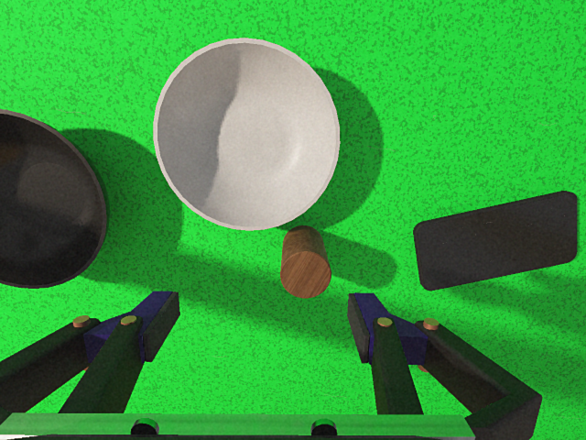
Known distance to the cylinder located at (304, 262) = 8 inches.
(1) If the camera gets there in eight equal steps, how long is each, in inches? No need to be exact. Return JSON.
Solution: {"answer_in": 1}
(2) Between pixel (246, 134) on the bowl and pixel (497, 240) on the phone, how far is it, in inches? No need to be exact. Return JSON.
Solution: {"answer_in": 8}
